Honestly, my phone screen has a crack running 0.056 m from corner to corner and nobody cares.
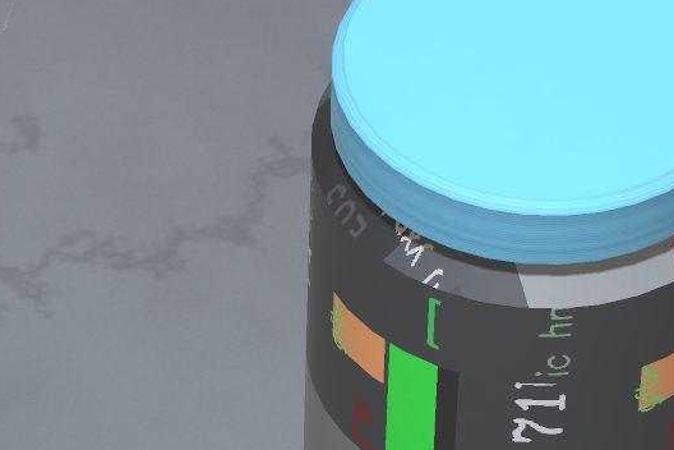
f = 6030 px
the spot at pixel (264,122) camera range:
1.193 m.
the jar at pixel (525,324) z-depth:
0.972 m.
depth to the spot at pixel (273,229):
1.171 m.
